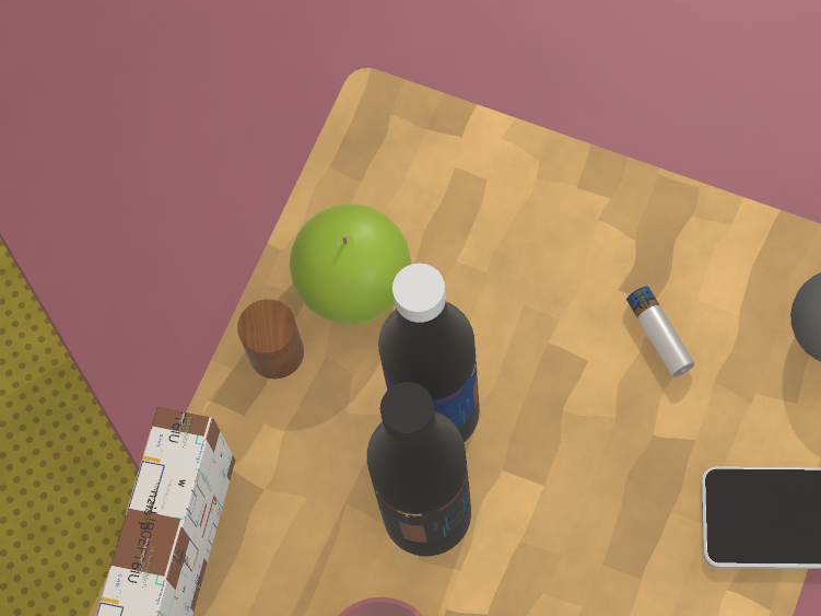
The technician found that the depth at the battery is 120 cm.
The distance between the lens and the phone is 116 cm.
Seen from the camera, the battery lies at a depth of 120 cm.
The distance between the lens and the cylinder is 116 cm.
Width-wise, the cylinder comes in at 4 cm.
